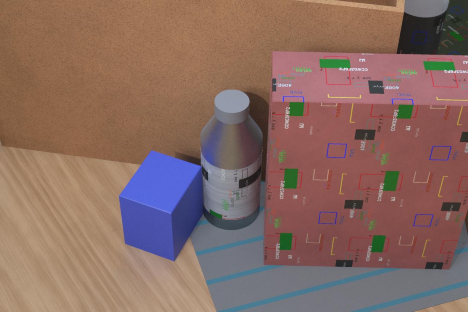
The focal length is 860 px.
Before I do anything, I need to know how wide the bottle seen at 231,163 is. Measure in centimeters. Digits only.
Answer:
5.4
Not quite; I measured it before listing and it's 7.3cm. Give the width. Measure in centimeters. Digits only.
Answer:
7.3
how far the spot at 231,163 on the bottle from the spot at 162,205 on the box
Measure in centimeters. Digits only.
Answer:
9.5
